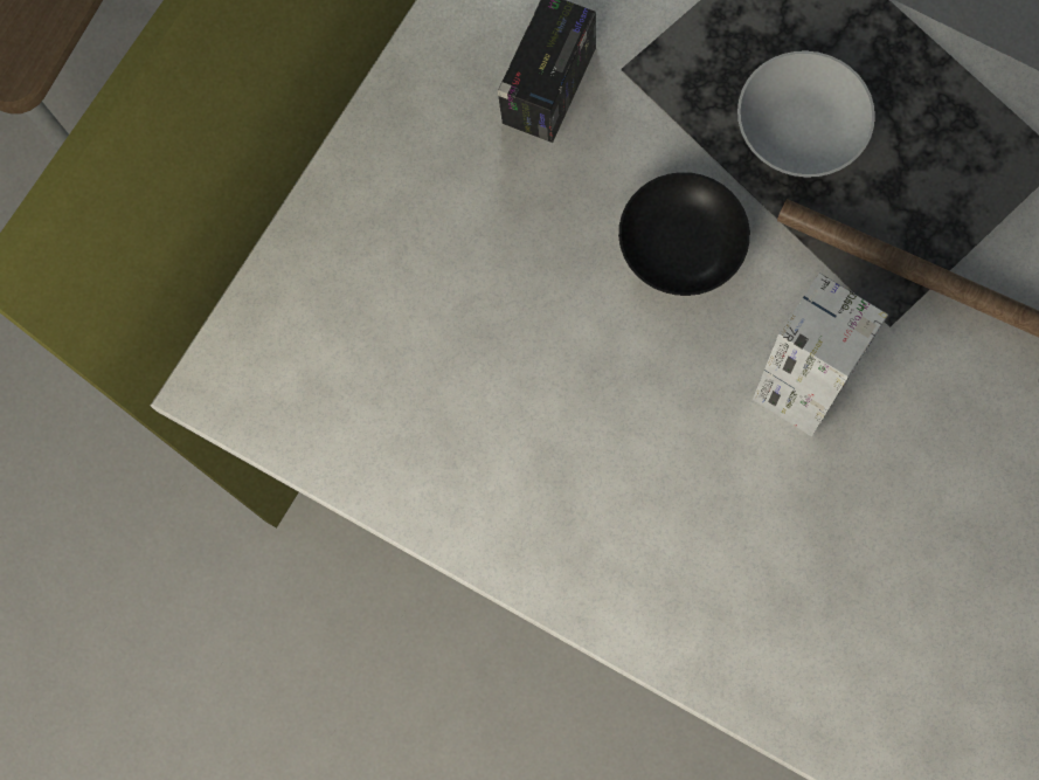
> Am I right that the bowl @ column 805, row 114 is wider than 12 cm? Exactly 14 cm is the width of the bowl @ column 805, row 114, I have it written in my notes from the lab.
Yes.
